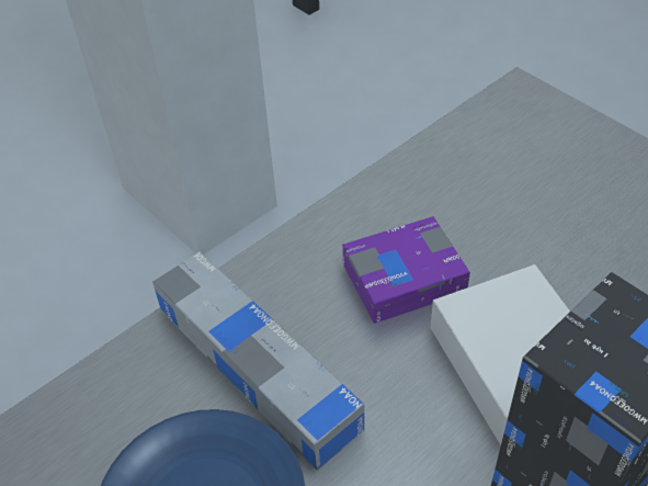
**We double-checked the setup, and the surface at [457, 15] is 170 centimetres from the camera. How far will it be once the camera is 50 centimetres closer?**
120 centimetres

